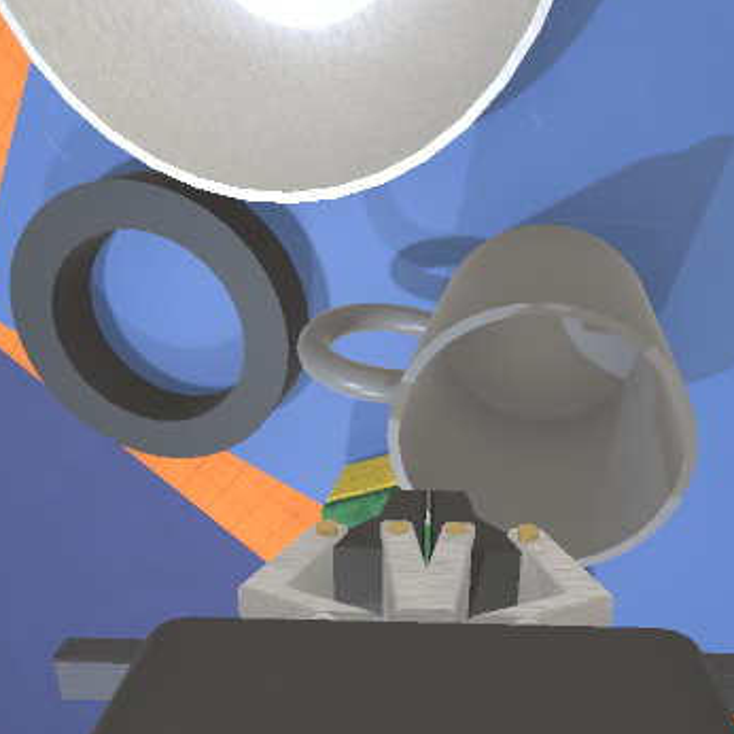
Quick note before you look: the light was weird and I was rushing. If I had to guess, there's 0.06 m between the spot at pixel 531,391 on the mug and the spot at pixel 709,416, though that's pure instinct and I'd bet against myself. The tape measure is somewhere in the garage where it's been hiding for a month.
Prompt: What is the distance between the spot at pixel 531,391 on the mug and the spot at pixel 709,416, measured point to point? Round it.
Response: About 0.07 m, straight-line.

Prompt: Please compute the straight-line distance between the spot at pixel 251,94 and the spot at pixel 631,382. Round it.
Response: Approximately 0.16 m.

